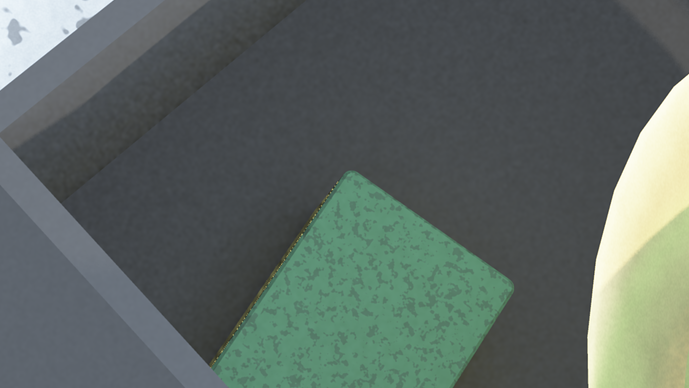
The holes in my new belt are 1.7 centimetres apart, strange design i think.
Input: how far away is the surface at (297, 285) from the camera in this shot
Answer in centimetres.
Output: It's 78.4 centimetres away.
